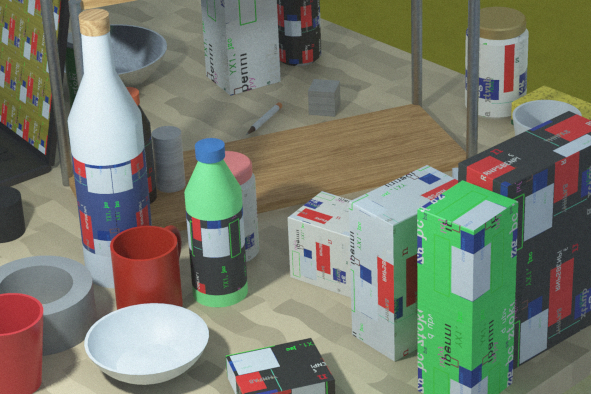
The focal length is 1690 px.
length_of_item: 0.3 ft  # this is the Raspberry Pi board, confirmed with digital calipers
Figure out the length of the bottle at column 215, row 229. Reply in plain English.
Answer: The span of the bottle at column 215, row 229 along its longest direction is 0.6 ft.
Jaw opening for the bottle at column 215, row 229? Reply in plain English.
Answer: The bottle at column 215, row 229 measures 0.2 ft across.
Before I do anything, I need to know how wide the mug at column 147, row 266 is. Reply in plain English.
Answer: The mug at column 147, row 266 has a width of 0.2 ft.
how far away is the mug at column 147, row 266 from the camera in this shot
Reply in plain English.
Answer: The distance between the lens and the mug at column 147, row 266 is 5.6 ft.
